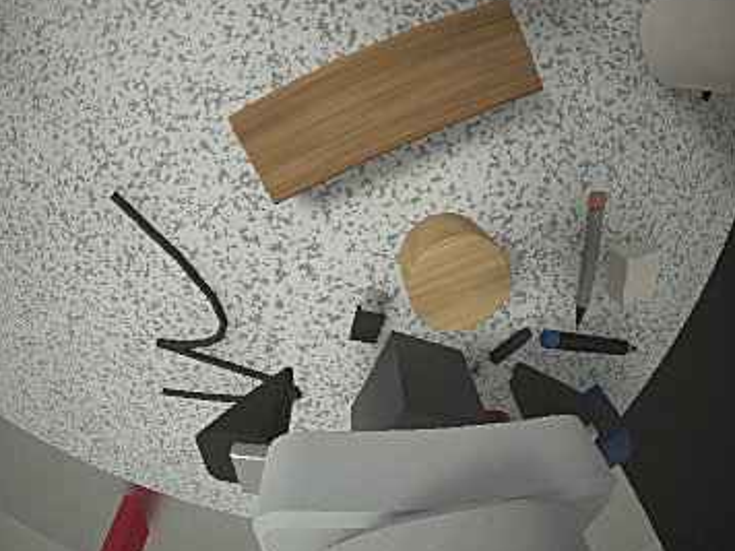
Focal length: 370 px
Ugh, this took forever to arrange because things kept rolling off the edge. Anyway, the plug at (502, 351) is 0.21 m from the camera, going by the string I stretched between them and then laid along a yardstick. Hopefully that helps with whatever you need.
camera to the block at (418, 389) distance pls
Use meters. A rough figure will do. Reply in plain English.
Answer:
That's 0.17 m.
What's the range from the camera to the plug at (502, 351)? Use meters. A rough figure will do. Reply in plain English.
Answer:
Using the given value, 0.21 m.
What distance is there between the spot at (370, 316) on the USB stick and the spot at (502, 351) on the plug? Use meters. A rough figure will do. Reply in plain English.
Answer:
Straight line: 0.08 m.
